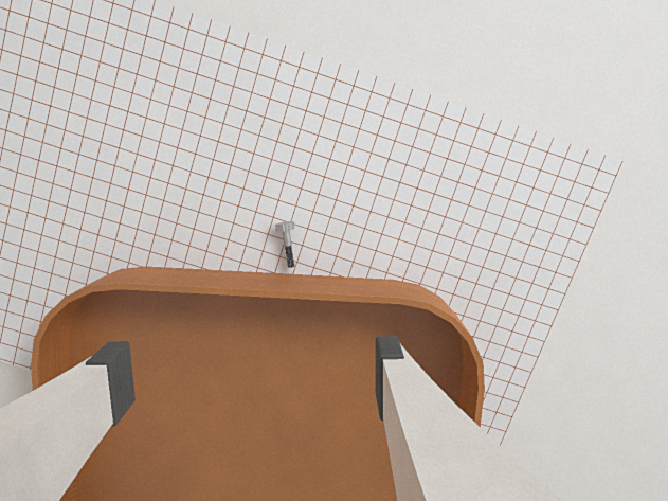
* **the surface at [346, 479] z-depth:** 36.7 cm
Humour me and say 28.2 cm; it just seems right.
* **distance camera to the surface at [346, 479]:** 36.7 cm
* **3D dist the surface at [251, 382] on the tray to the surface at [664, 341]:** 28.2 cm
